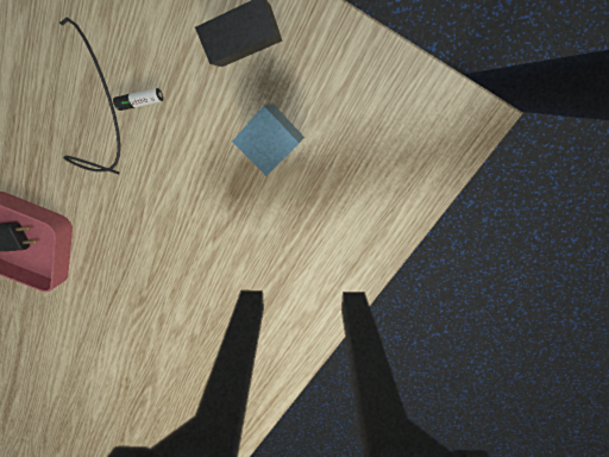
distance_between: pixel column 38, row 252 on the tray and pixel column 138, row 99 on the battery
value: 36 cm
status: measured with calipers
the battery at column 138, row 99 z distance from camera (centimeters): 43
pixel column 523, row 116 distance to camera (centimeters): 136
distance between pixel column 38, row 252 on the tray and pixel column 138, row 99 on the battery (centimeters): 36
